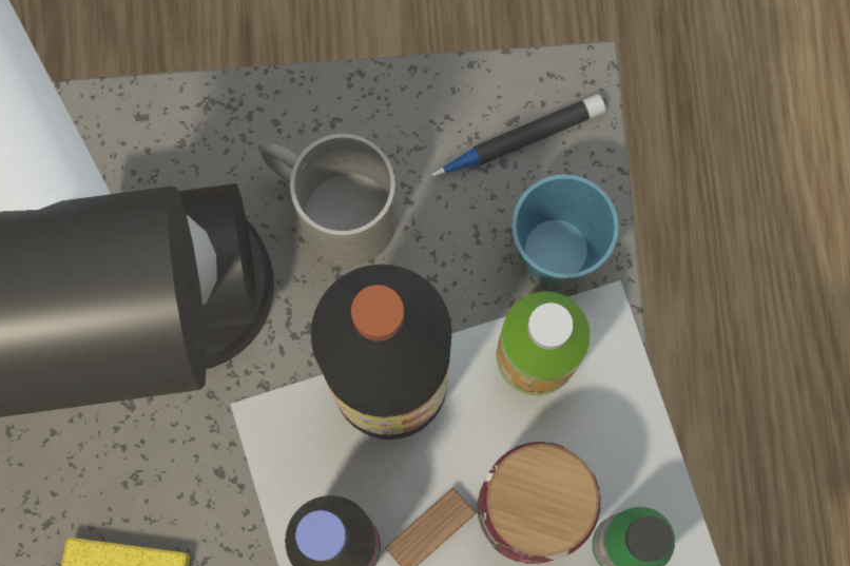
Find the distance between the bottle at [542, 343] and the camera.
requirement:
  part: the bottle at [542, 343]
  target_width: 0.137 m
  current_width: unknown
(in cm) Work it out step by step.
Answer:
Physical size: about 6.1 cm
Edges: (503, 324), (580, 363)
Size in pixels = sqrt((580 - 503)^2 + (363 - 324)^2) = 86 px
Focal length: about 1560 px
Distance from the camera = focal length * physical size / size in pixels = 1560 * 6.1 / 86 = 110.7 cm
